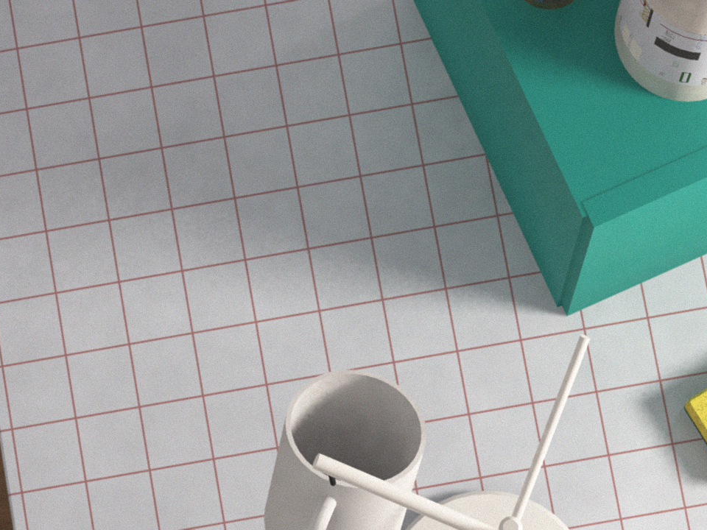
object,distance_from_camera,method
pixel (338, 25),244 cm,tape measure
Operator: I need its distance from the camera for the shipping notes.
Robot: 244 cm
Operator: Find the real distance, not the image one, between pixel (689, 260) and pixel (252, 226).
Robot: about 35 cm
